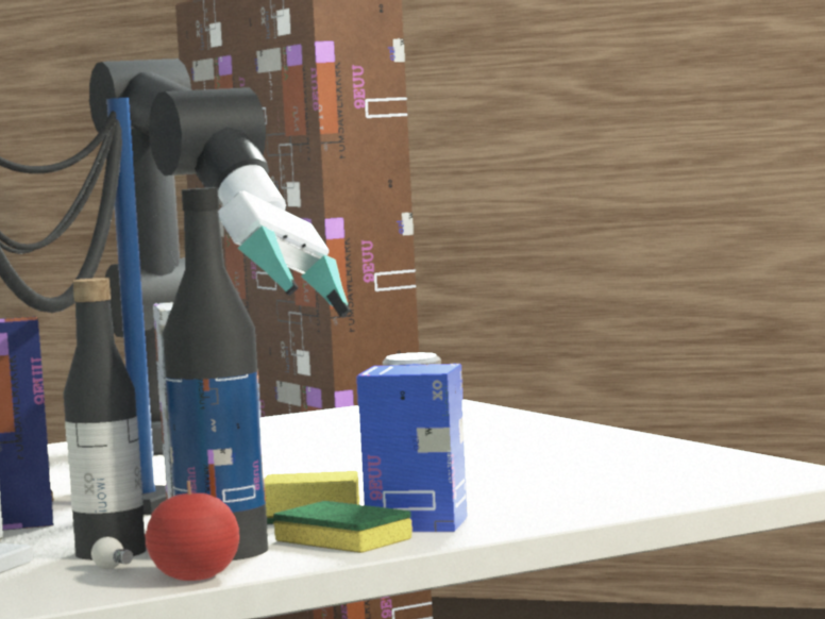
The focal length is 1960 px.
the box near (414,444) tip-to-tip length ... 14 centimeters
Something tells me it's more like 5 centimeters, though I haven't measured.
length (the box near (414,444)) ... 14 centimeters
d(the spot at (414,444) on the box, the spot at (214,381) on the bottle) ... 19 centimeters
